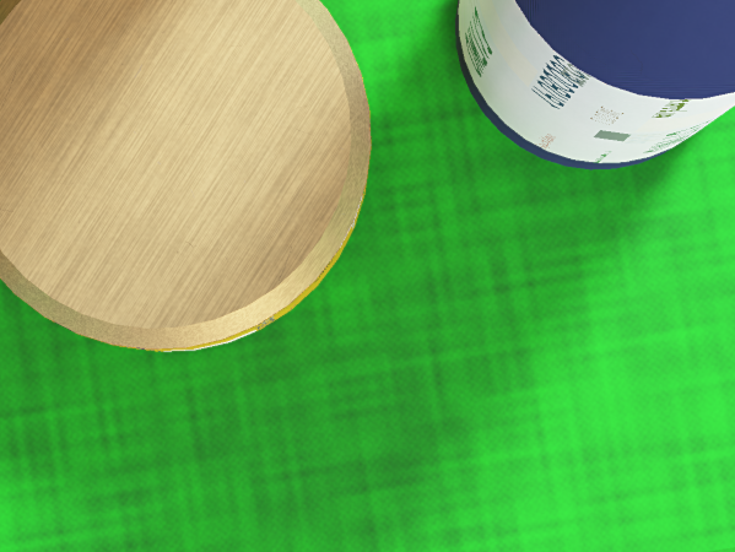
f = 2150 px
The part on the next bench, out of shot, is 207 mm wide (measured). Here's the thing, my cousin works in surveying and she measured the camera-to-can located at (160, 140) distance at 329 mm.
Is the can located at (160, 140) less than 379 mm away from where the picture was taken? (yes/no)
yes

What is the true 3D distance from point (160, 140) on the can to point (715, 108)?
89 mm

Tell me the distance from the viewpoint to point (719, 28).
244 mm

